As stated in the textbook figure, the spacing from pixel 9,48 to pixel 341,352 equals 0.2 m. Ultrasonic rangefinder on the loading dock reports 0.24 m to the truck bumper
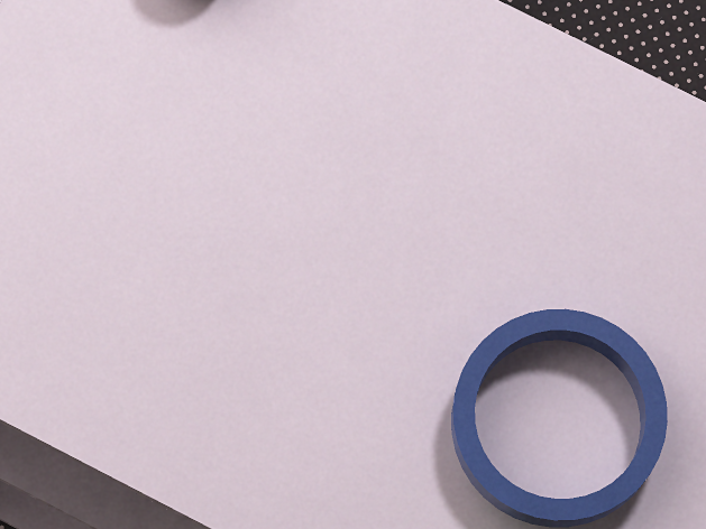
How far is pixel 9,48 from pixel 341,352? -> 0.2 m.
